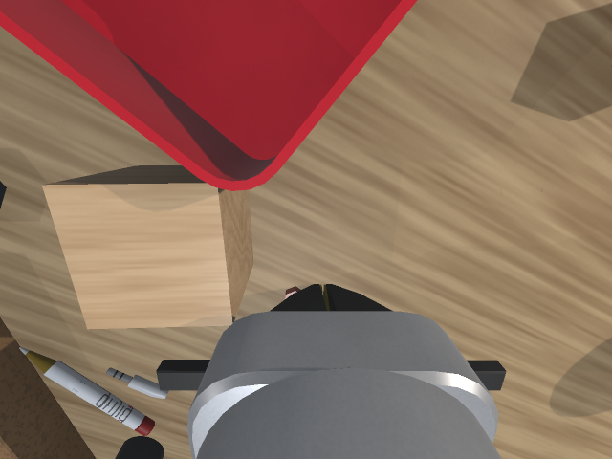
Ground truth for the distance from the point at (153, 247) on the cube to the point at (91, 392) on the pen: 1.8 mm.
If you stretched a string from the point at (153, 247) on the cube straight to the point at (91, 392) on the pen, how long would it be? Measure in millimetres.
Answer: I think there's been a mix-up: it looks like 135 mm, not 1.8 mm.
